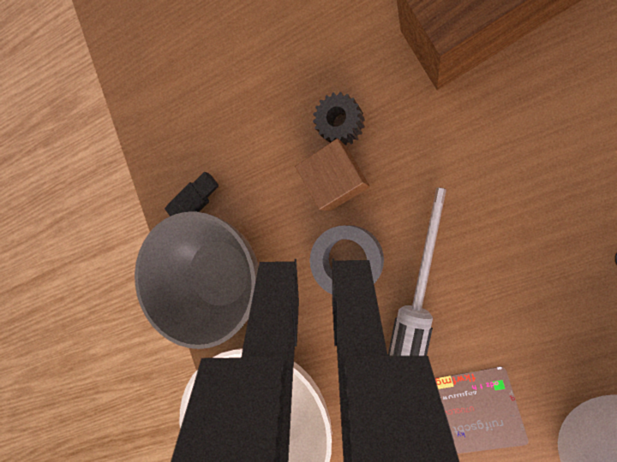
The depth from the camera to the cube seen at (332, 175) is 263 millimetres.
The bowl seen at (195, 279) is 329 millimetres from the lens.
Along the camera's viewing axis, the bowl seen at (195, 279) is 329 millimetres out.
